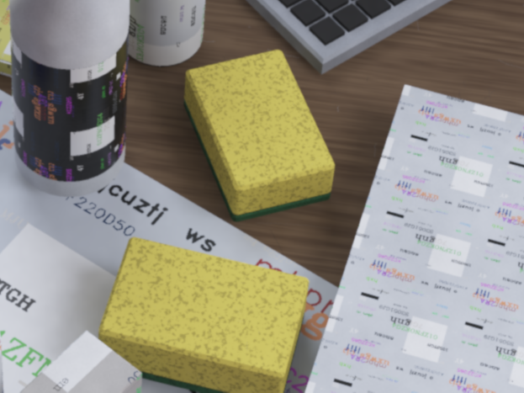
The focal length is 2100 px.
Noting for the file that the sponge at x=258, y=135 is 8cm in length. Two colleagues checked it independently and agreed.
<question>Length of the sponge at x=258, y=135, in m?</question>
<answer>Based on your figure, 0.08 metres.</answer>
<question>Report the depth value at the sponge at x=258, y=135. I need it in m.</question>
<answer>The camera is 1 metre from the sponge at x=258, y=135.</answer>
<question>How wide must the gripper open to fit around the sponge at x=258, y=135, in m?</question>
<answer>0.05 metres</answer>
